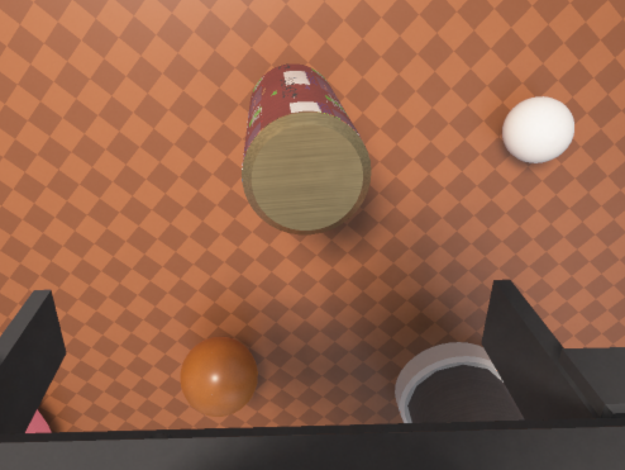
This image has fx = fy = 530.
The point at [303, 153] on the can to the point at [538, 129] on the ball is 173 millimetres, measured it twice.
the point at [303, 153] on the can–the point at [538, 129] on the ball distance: 173 millimetres
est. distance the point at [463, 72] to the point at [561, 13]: 63 millimetres
